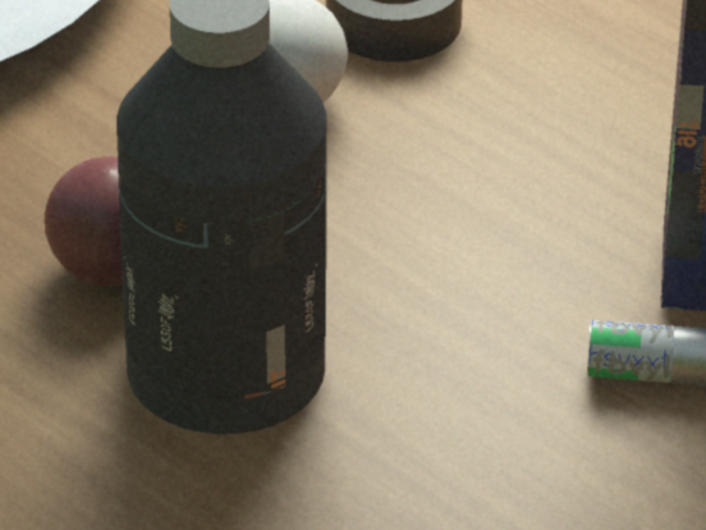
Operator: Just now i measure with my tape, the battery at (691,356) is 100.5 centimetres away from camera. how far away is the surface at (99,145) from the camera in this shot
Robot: Relative to the camera, the surface at (99,145) sits at a depth of 109.5 centimetres.
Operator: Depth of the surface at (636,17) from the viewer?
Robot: The surface at (636,17) sits 114.6 centimetres from the camera.
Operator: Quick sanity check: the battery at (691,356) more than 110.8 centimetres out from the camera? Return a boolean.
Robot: false
